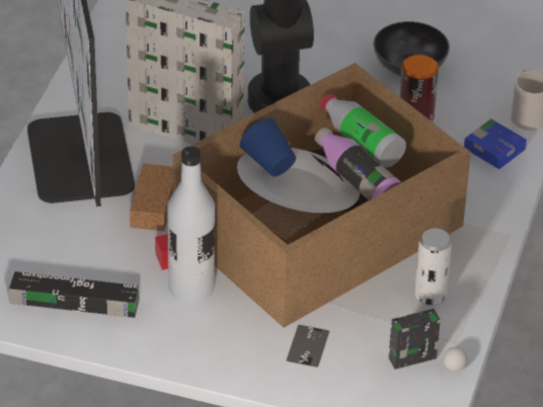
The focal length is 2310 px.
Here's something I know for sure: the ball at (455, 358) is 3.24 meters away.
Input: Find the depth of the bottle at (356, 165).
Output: 3.38 meters
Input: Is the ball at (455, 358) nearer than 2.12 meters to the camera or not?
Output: nope
